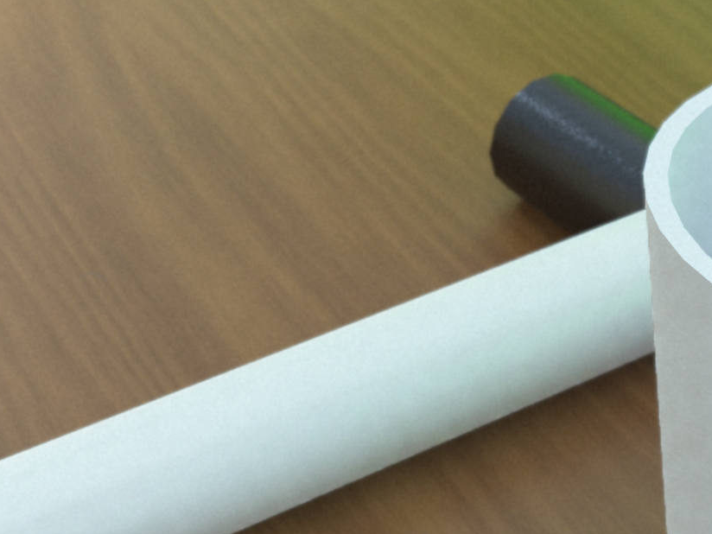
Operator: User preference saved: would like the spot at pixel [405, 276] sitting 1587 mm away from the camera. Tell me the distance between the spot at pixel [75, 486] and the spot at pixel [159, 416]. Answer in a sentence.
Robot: Going straight from the spot at pixel [75, 486] to the spot at pixel [159, 416] covers 20 mm.
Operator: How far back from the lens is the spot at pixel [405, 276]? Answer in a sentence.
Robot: The camera is separated from the spot at pixel [405, 276] by 420 mm.
